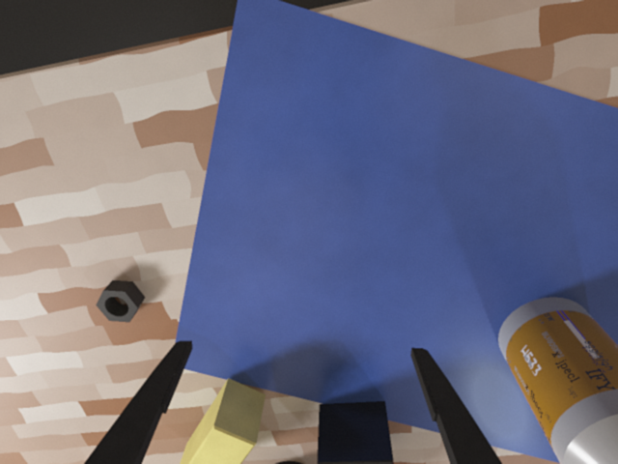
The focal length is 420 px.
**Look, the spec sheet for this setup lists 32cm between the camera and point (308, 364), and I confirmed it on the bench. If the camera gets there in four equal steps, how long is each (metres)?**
0.08 metres

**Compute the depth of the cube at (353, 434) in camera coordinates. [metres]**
about 0.306 metres

